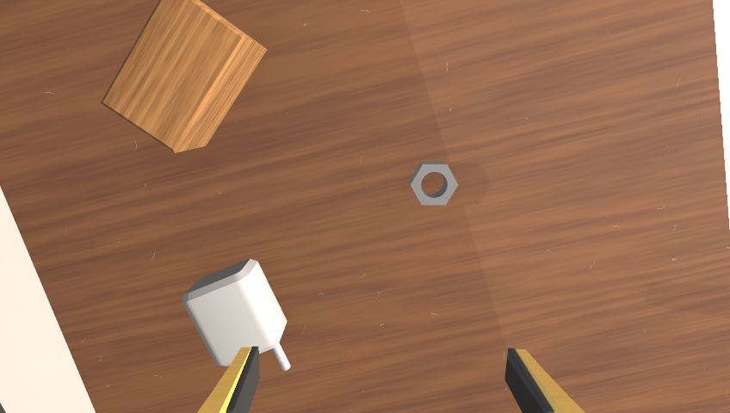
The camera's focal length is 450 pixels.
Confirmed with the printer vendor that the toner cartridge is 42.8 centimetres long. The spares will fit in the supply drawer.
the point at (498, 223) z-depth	22.2 centimetres
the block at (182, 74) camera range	17.1 centimetres
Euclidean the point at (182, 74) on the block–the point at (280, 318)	12 centimetres
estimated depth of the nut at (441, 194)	21.2 centimetres
